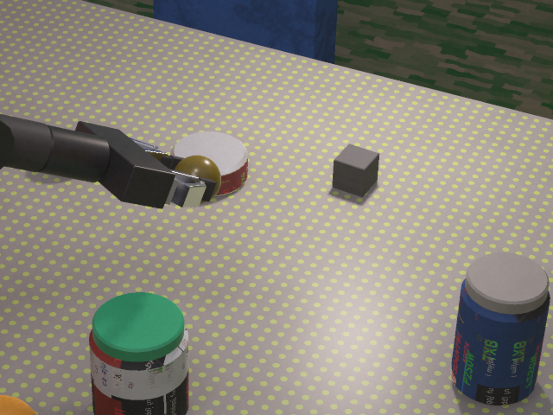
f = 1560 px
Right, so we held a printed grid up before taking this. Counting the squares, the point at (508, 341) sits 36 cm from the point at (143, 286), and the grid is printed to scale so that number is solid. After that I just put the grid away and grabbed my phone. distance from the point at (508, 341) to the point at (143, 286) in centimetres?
36
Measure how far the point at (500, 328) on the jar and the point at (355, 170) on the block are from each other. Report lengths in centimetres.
33
